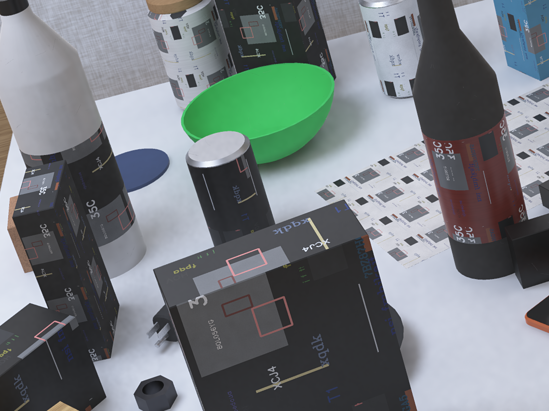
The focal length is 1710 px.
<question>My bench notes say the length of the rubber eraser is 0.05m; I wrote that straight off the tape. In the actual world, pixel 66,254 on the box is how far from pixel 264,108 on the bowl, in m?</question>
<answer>0.46m</answer>
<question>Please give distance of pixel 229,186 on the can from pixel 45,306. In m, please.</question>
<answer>0.24m</answer>
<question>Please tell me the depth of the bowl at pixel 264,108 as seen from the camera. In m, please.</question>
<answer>1.97m</answer>
